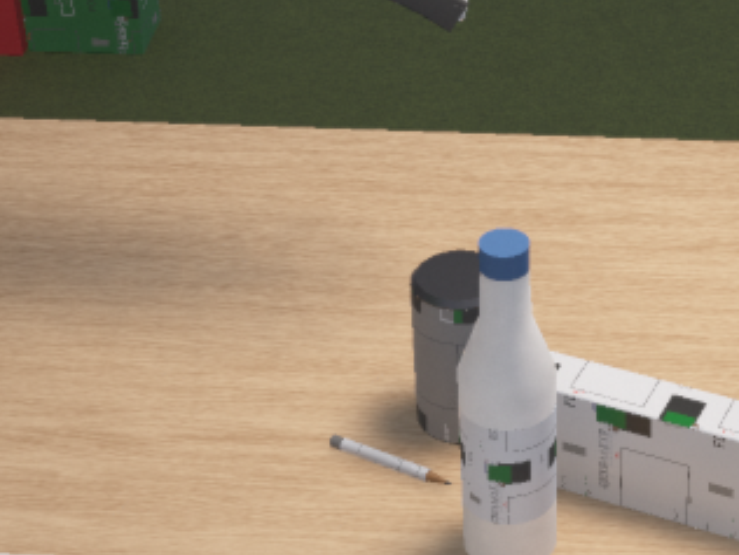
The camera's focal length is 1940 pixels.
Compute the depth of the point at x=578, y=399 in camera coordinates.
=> 1.24 meters.
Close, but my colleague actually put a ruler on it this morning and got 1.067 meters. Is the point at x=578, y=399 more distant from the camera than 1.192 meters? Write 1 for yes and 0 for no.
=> 0
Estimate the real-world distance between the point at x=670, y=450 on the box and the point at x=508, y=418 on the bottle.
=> 0.111 meters
